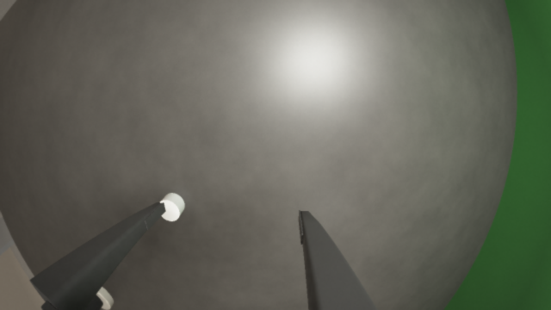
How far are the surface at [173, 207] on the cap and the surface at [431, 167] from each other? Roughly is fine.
Somewhere around 0.32 meters.

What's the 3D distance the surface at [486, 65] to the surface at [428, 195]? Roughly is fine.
Approximately 0.25 meters.

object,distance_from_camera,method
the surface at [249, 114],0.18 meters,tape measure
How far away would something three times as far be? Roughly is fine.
Going by the figure you gave, it's 0.54 meters.

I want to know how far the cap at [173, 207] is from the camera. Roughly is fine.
Depth: 0.18 meters.

